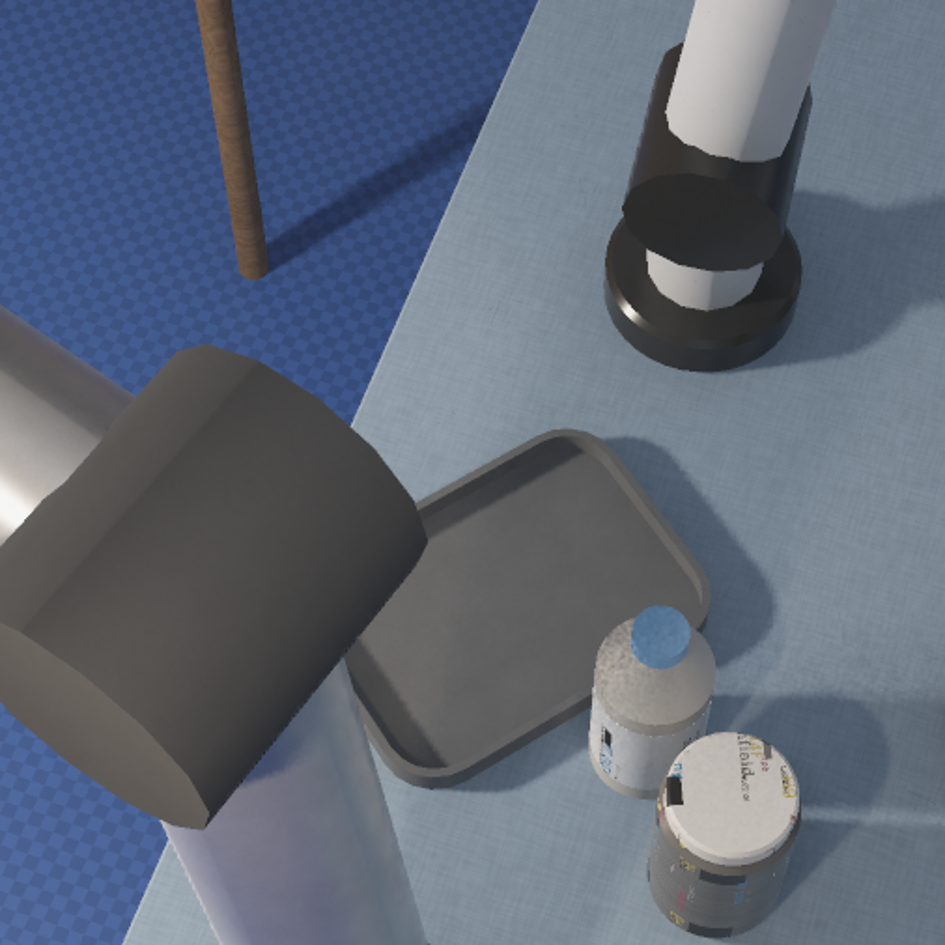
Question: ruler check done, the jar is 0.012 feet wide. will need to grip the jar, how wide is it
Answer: About 0.2 feet, going by the photo. Is 0.012 feet a typo?

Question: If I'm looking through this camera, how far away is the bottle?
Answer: 4.2 feet

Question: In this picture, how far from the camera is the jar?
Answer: 4 feet

